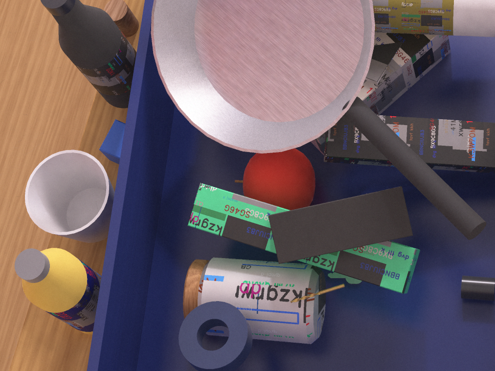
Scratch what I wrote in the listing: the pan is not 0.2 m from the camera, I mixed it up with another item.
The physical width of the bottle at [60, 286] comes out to 0.06 m.
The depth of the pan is 1.26 m.
